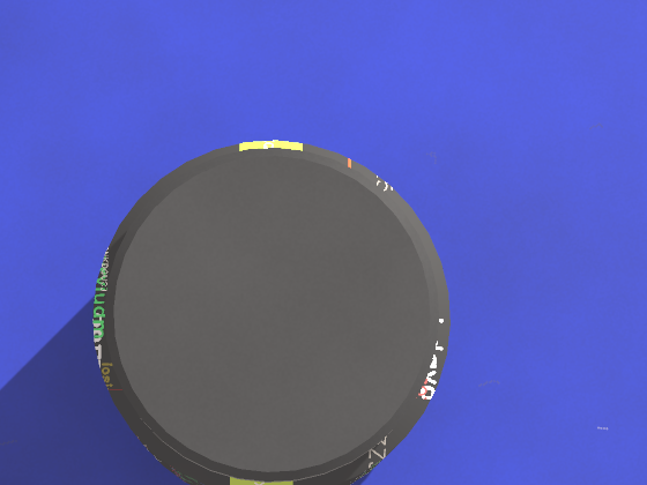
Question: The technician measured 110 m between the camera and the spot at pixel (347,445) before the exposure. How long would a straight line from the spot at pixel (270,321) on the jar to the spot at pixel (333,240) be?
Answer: 2.2 cm.

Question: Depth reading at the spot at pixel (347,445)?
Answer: About 109.8 cm, going by the photo. Is 110 m a typo?

